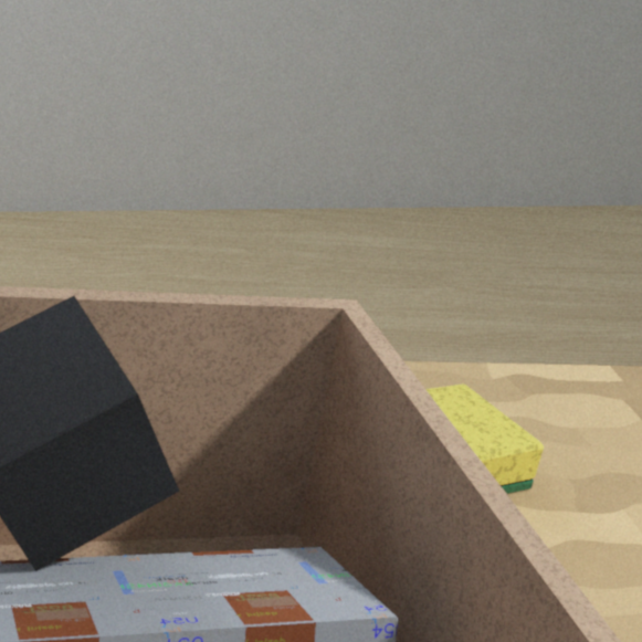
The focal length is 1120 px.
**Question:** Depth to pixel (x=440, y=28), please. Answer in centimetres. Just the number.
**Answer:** 310.1

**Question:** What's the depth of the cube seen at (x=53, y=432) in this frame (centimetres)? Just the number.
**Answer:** 33.8

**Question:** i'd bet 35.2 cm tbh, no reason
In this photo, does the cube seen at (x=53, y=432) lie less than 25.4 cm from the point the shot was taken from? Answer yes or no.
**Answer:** no

